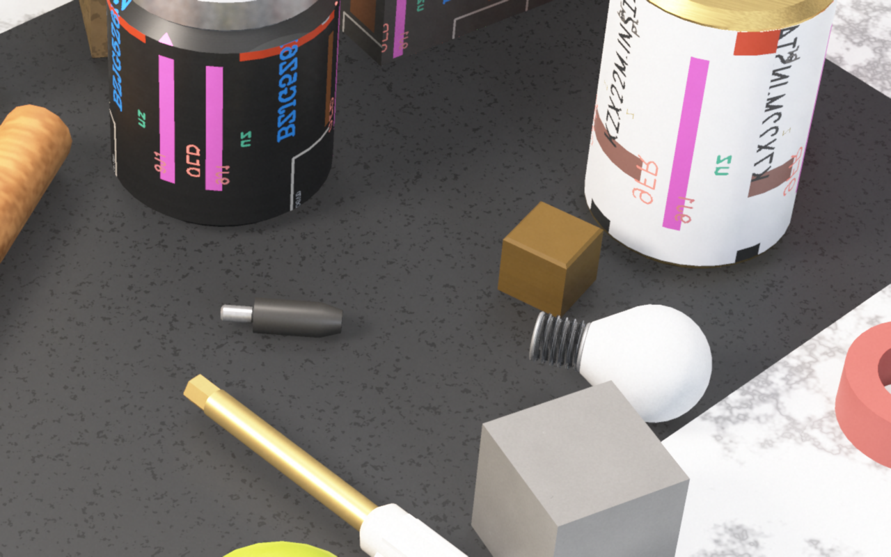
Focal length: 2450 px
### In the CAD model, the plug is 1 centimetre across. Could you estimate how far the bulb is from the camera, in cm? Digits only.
67

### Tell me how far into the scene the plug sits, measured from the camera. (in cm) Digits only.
70

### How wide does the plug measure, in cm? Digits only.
1

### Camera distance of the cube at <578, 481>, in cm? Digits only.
62

